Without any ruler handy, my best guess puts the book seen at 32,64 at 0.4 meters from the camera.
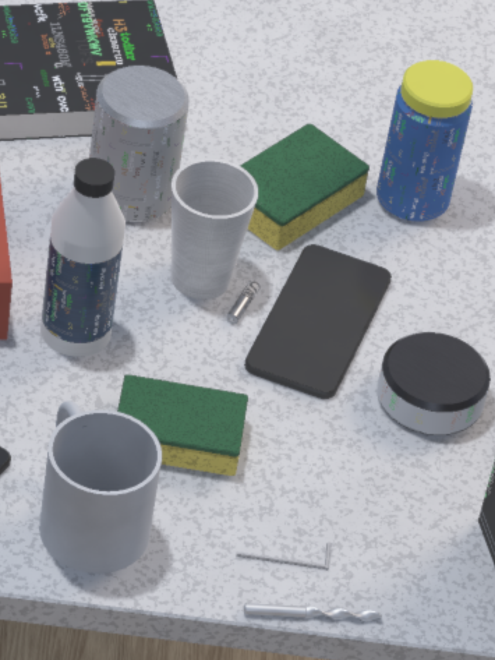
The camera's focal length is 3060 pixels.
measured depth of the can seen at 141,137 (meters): 2.4
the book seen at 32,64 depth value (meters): 2.6
